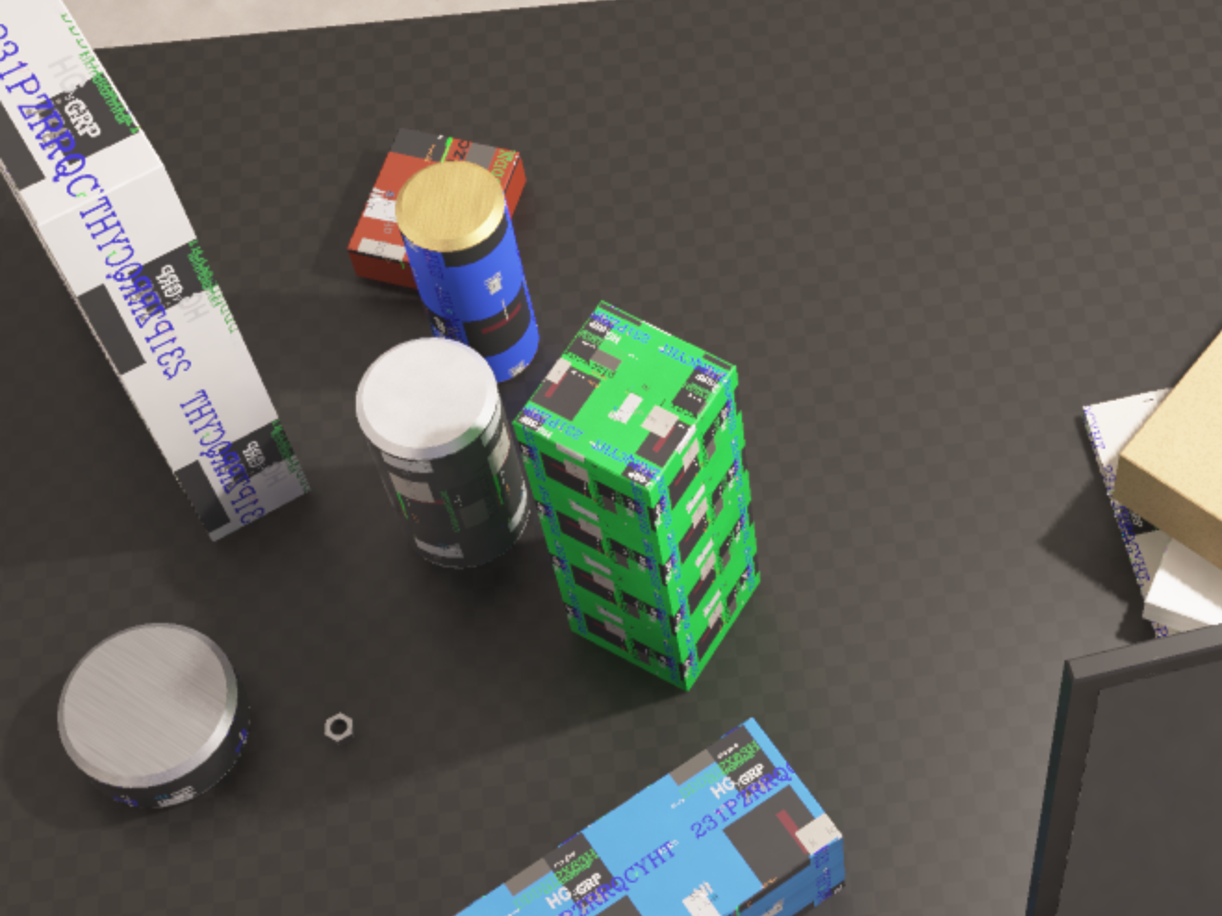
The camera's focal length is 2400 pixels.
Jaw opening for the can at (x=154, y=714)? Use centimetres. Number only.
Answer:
8.3
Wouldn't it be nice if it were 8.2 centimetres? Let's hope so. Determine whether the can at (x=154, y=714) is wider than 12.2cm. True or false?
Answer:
False
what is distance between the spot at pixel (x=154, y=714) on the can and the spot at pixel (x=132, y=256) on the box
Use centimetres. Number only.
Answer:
24.1
